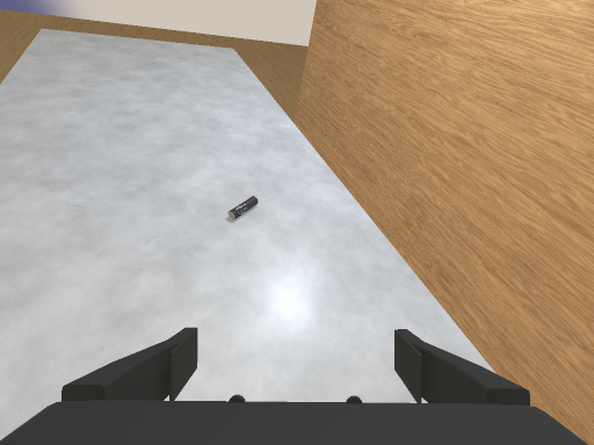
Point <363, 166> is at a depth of 94.1 centimetres.
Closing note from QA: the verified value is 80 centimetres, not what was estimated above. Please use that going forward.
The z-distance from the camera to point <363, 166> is 80 centimetres.
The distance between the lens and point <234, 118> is 53.5 centimetres.
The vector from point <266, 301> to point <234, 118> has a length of 39.4 centimetres.
